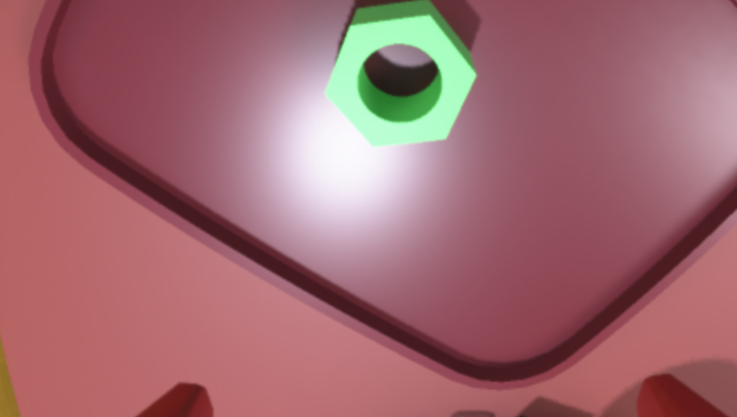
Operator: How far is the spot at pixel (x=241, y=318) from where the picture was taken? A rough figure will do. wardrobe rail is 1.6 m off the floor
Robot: 0.26 m
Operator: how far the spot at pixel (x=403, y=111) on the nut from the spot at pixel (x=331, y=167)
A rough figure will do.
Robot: 0.04 m
